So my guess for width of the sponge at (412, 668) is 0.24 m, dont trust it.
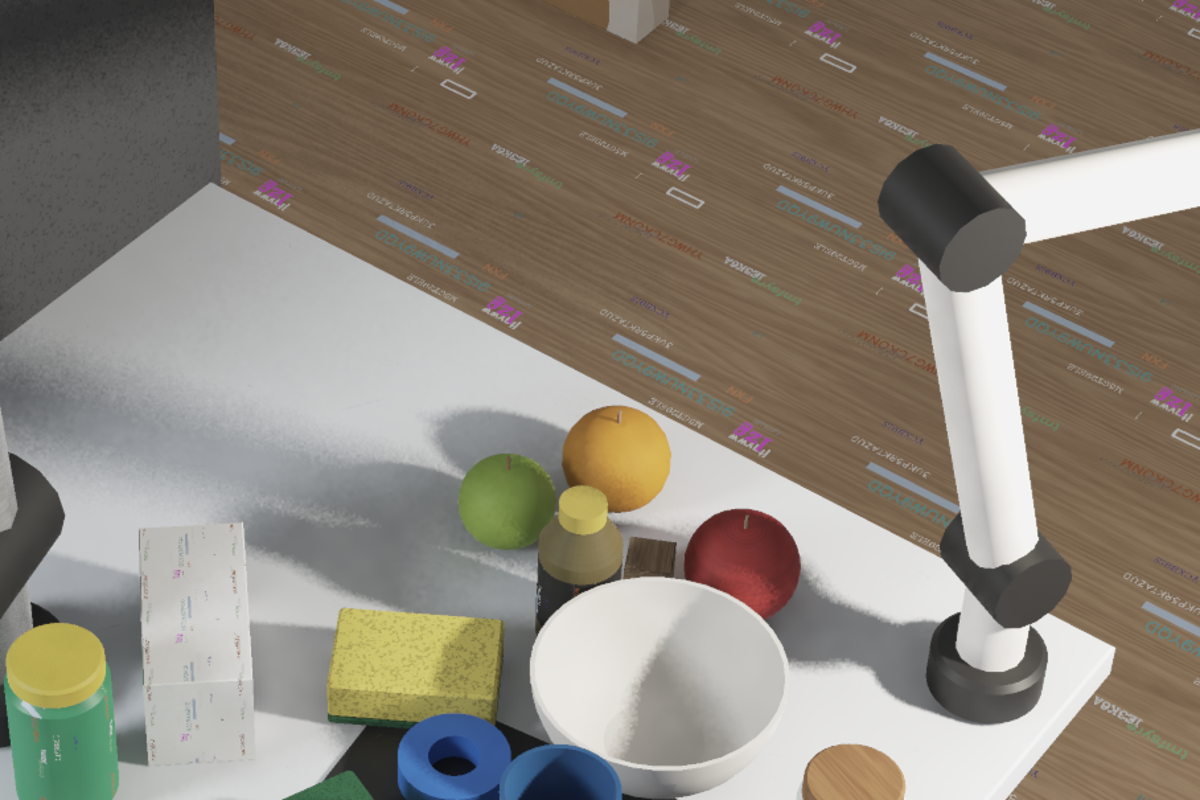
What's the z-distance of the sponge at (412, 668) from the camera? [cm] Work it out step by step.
True size: about 7.2 cm
Opposite edges: (411, 726), (419, 614)
Size in the image = sqrt((419 - 411)^2 + (726 - 614)^2) = 112 px
Focal length: about 3290 px
Depth = focal length * true size / size in the image = 3290 * 7.2 / 112 = 211.5 cm
